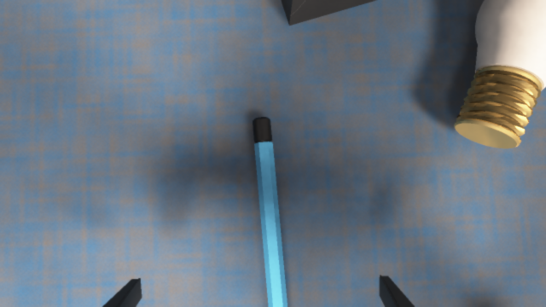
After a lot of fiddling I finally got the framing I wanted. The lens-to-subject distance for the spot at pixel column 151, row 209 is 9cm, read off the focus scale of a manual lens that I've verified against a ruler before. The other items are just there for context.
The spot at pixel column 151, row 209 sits 9cm from the camera.
